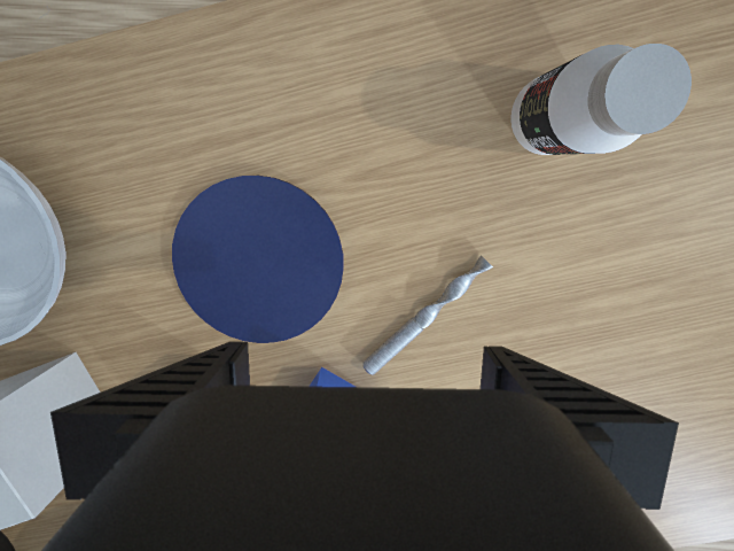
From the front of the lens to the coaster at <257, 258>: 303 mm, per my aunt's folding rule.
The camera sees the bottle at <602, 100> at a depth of 183 mm.
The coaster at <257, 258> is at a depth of 303 mm.
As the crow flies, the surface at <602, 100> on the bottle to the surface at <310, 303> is 212 mm.
